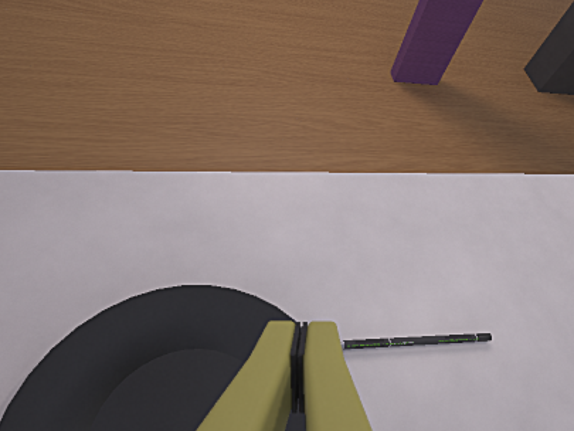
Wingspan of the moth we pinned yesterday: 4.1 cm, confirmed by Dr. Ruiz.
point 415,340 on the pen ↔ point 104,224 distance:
27.3 cm.
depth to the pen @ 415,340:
29.1 cm.
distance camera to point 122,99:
148.3 cm.
